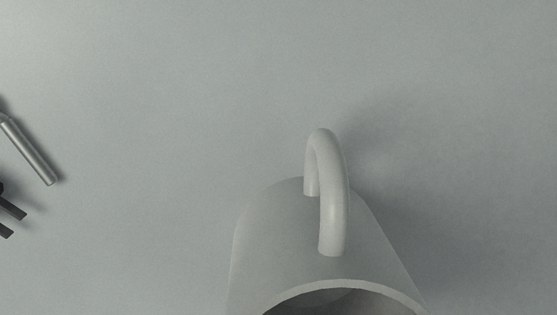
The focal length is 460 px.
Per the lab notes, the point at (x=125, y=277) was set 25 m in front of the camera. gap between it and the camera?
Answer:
It looks closer to 25.2 centimeters, so I'd double-check that 25 m.
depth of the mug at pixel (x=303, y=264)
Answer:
15.5 centimeters
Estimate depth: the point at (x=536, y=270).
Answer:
26.1 centimeters
